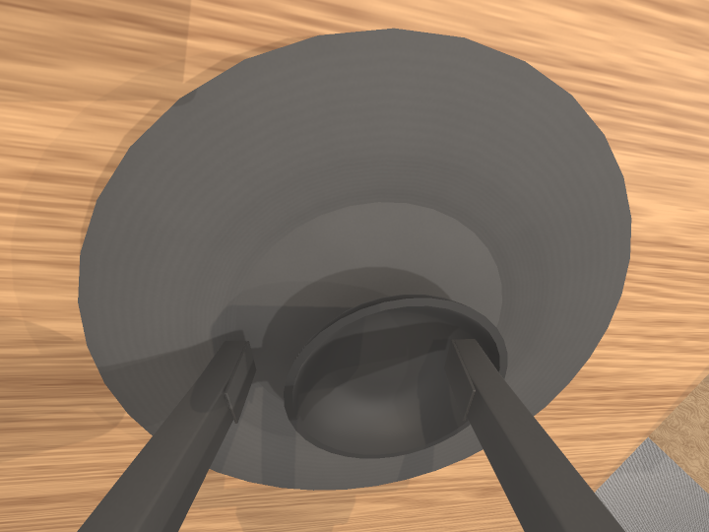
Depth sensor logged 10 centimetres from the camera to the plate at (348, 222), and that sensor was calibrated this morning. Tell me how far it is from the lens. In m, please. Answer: 0.1 m.
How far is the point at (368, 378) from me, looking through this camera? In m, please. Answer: 0.132 m.
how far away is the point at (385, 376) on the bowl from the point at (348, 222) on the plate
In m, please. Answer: 0.078 m.
